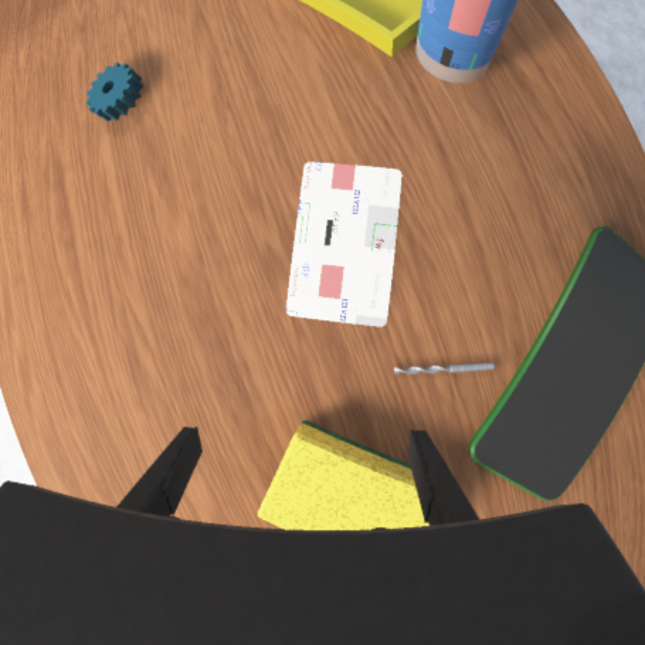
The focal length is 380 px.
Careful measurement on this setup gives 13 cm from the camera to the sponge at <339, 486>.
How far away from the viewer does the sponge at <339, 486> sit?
It's 13 cm away.

